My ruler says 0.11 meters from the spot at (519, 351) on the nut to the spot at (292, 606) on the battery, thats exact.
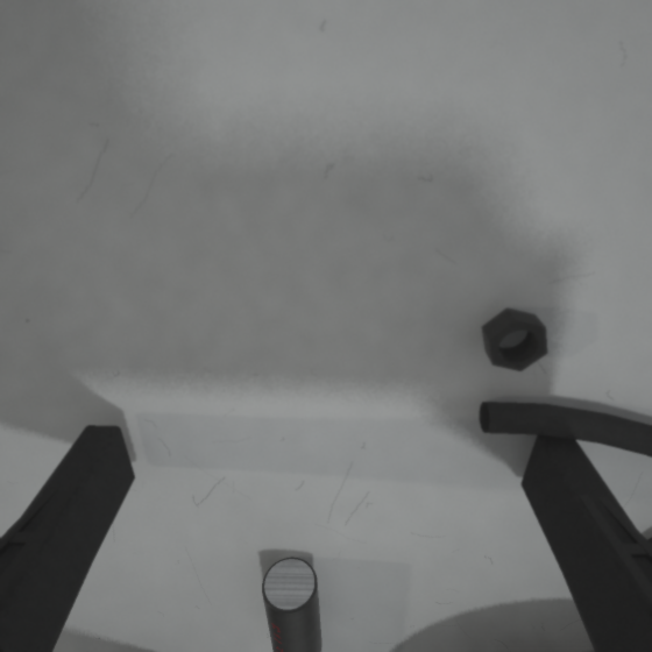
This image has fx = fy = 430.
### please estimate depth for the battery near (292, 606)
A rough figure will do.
Approx. 0.14 meters

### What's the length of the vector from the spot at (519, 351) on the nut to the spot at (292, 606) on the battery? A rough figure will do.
0.11 meters

